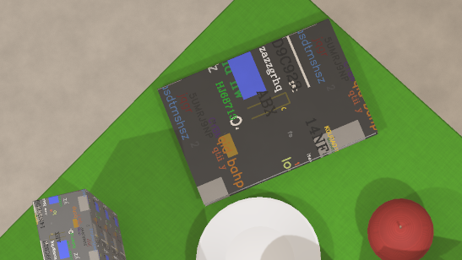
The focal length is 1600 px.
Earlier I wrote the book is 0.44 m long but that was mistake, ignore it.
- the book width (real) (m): 0.16
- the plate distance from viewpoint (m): 1.91
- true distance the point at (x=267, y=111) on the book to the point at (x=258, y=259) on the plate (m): 0.18
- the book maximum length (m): 0.22
